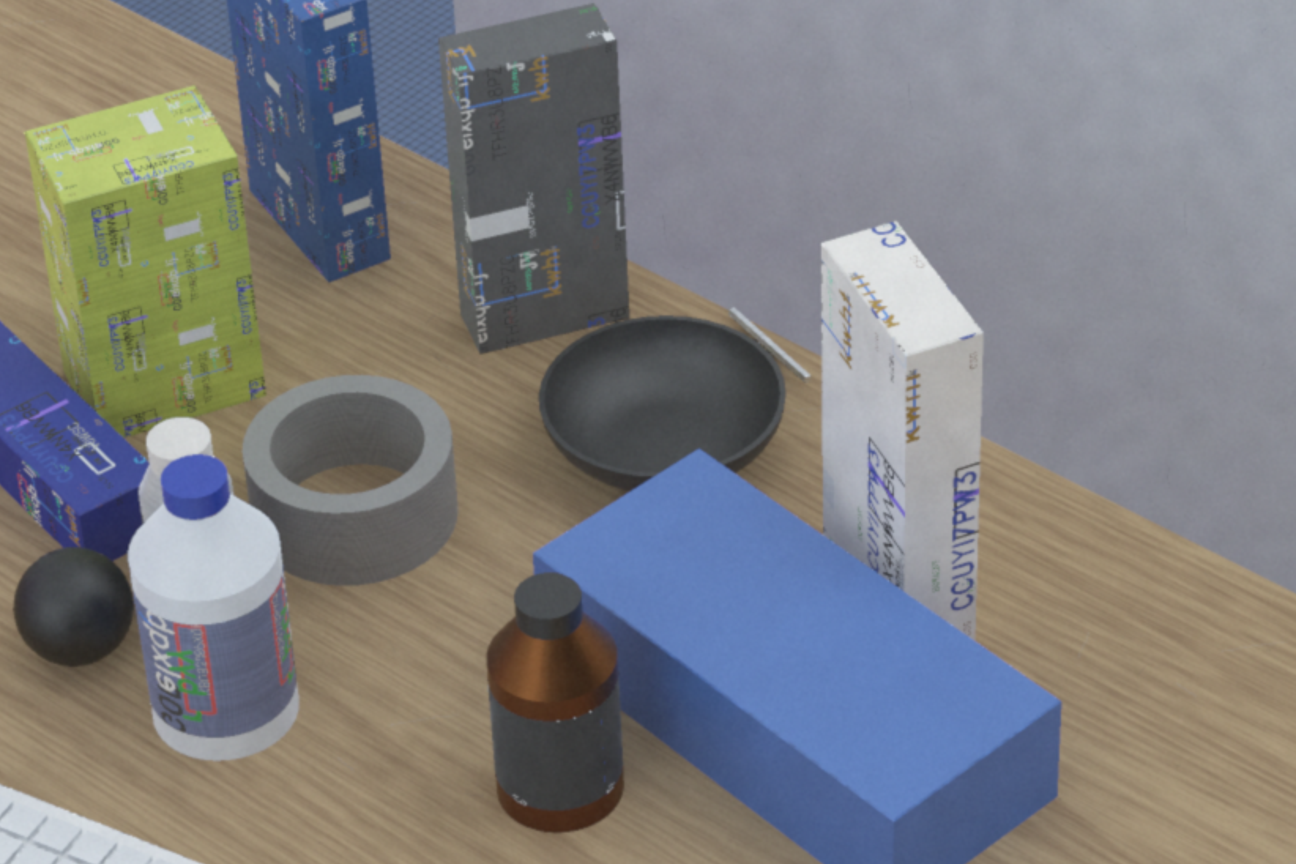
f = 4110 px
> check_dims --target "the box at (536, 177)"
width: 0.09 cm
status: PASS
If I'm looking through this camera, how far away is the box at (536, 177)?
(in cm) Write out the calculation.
0.09 cm can't be right, so I'll go by the picture.
Physical size: about 8.8 cm
Endpoints: (450, 185), (621, 172)
Size in the image = sqrt((621 - 450)^2 + (185 - 172)^2) = 171 px
Depth = focal length * physical size / size in the image = 4110 * 8.8 / 171 = 211.5 cm
